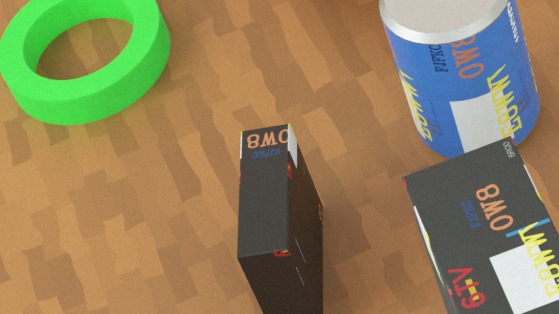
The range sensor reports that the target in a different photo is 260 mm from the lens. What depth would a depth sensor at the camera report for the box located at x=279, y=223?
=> 983 mm
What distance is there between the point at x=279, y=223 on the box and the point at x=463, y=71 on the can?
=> 133 mm
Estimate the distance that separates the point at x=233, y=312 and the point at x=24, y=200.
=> 175 mm
